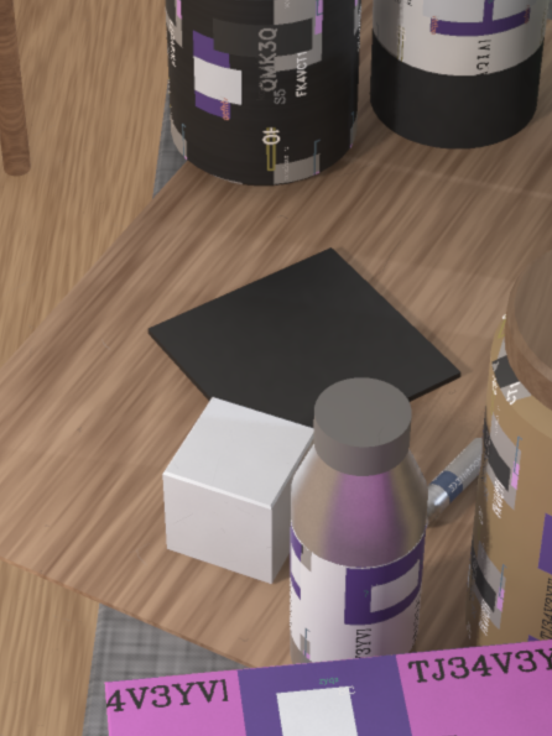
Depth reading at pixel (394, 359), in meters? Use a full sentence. The camera depth at pixel (394, 359) is 0.824 metres.
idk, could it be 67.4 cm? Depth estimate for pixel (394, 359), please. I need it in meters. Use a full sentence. Pixel (394, 359) sits 0.824 metres from the camera.
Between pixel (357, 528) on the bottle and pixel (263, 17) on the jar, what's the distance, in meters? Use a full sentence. In the real scene, pixel (357, 528) on the bottle and pixel (263, 17) on the jar are separated by 0.27 metres, point to point.
